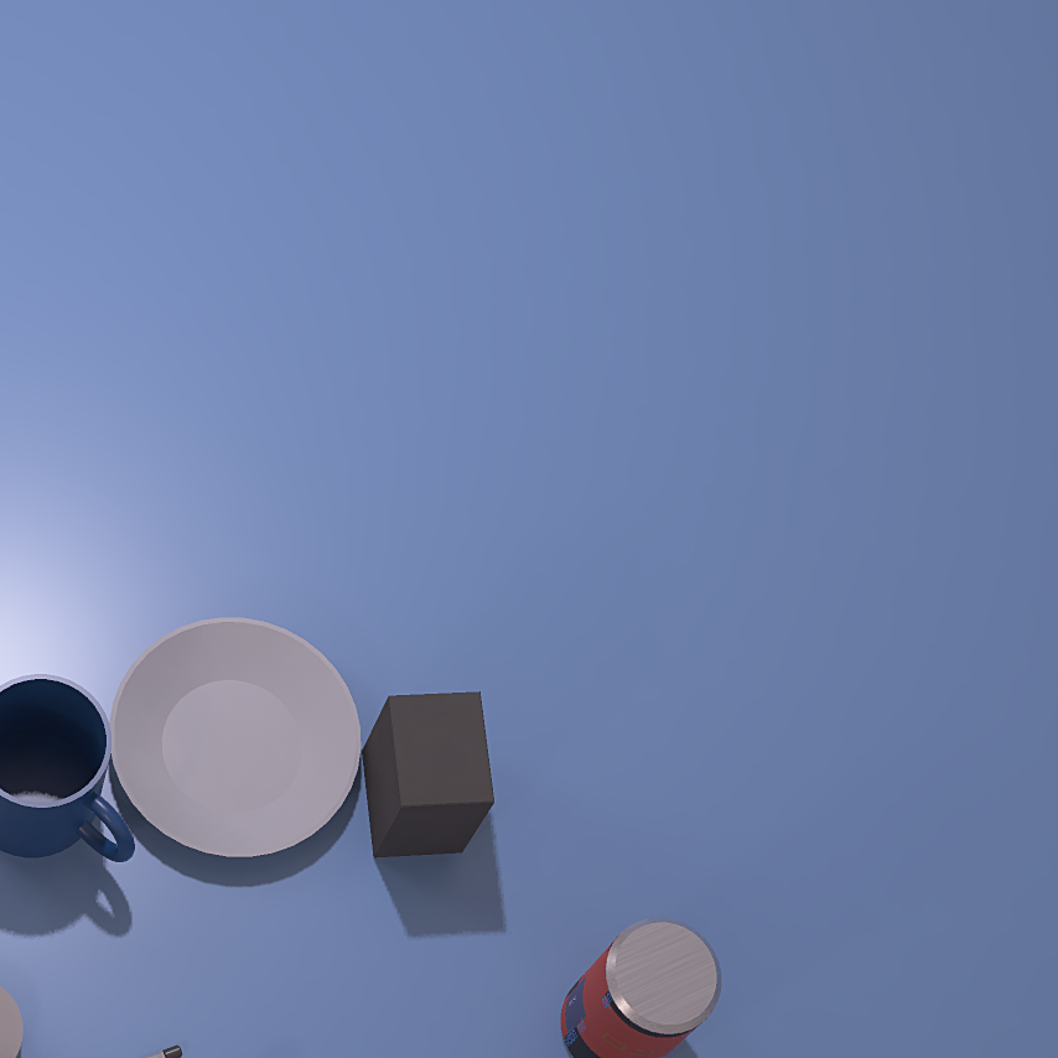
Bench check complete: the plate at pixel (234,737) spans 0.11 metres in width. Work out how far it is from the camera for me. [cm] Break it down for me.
Physical size = 11.0 cm (your figure)
Edges: (112, 737), (359, 737)
Size in the image = 359 − 112 = 247 px
Focal length ≈ 2840 px
Distance = focal length × physical size / size in the image = 2840 × 11.0 / 247 = 126.5 cm
